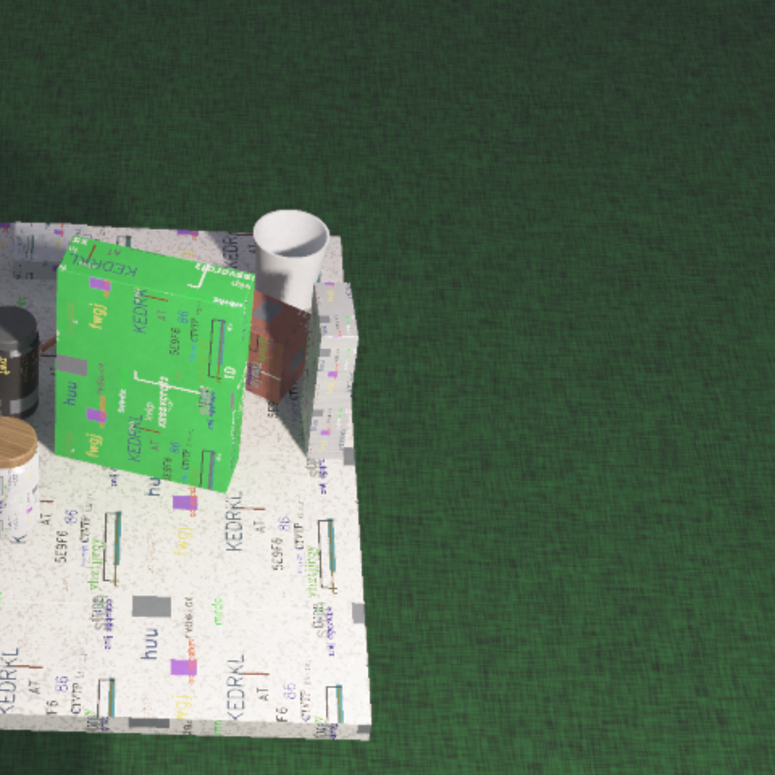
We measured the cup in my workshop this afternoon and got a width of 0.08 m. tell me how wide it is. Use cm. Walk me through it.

Physical size: about 8.0 cm (as stated)
Answer: 8.0 cm
